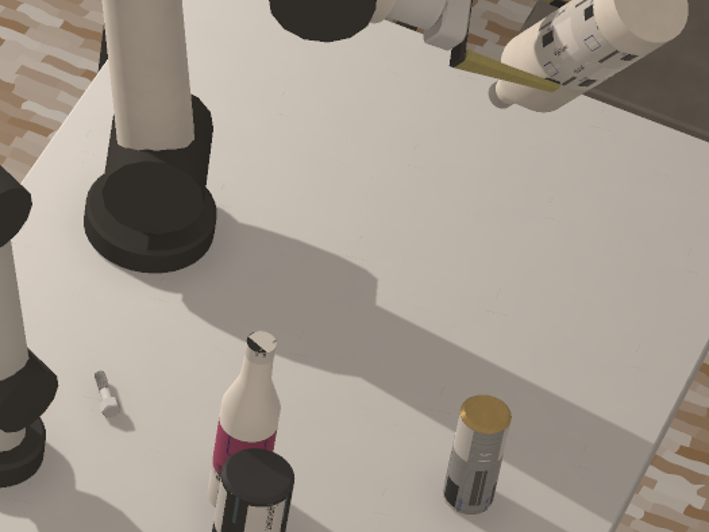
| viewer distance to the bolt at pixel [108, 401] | 4.9 m |
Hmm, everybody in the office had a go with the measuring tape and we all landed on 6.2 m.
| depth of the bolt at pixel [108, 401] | 6.2 m |
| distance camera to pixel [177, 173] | 6.3 m |
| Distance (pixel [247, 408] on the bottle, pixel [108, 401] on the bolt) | 0.3 m |
